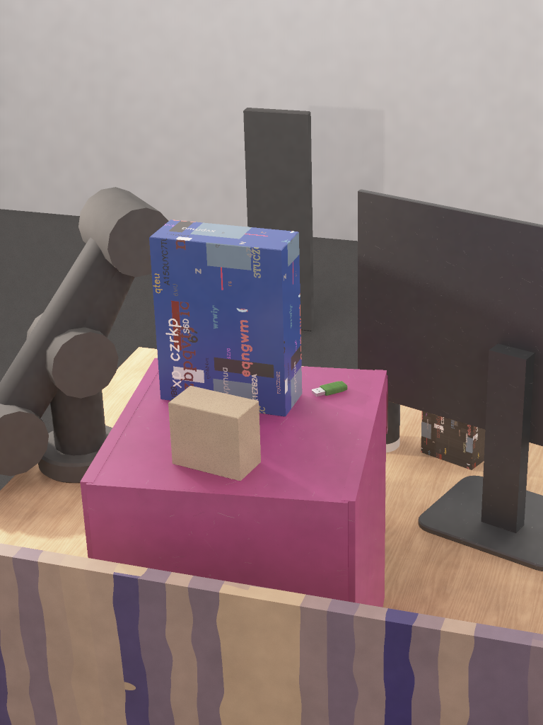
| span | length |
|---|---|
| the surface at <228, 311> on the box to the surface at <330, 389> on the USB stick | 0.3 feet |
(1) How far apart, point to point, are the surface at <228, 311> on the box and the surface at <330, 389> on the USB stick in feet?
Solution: 0.3 feet
